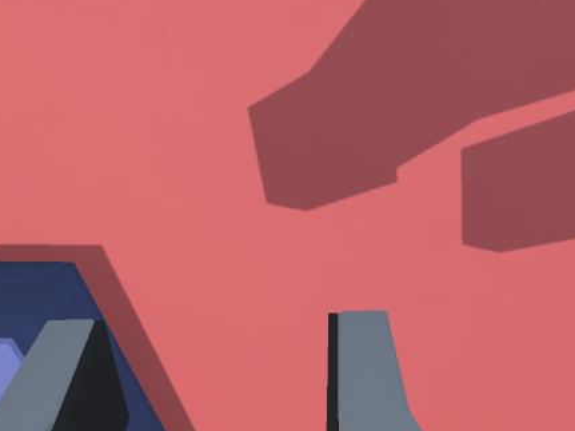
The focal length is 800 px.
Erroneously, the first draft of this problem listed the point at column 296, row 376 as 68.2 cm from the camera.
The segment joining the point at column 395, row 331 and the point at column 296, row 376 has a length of 3.3 cm.
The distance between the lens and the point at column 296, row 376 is 19.6 cm.
